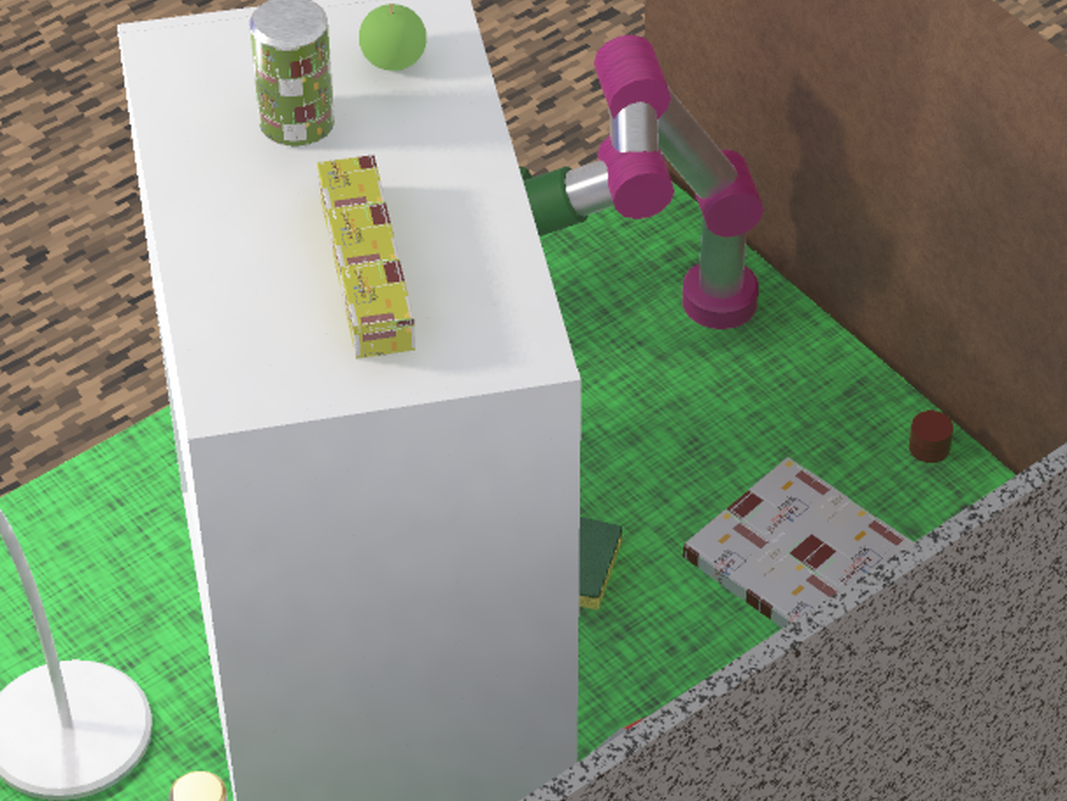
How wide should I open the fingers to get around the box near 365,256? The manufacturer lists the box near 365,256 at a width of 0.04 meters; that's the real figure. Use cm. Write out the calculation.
Real size = 4.0 cm (given)
There's nothing to calculate: the width is 4.0 cm.
